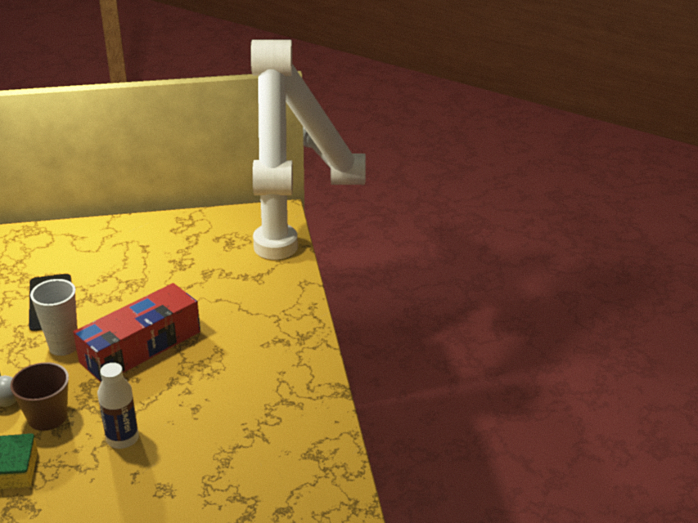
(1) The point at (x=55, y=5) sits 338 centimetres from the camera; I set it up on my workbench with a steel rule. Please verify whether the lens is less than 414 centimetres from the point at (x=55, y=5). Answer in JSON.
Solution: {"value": true}
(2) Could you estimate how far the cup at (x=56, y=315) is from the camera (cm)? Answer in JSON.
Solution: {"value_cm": 118}
